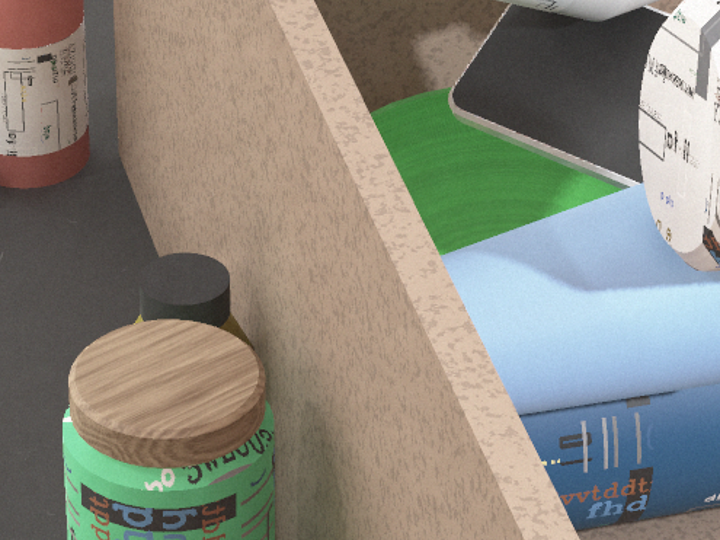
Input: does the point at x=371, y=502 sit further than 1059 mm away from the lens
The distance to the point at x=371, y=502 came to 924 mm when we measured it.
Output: nope
